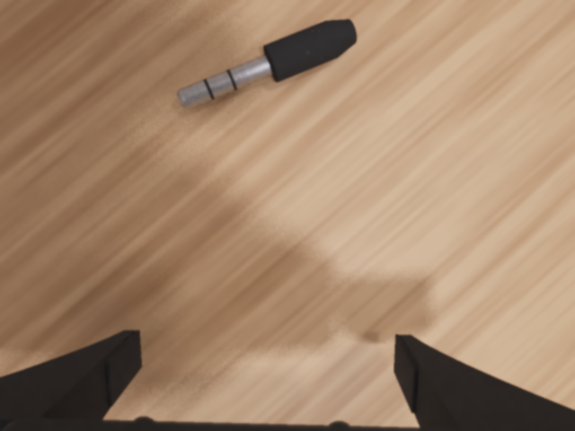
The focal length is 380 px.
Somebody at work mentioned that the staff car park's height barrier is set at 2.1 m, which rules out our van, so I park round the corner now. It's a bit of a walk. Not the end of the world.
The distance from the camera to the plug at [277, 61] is 0.111 m.
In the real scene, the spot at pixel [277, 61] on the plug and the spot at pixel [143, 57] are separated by 0.043 m, point to point.
